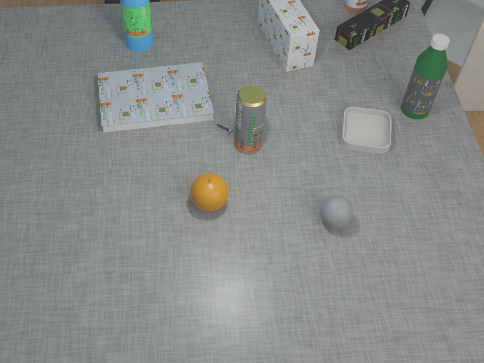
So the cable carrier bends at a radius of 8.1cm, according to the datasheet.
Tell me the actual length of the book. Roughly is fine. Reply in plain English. 22cm.
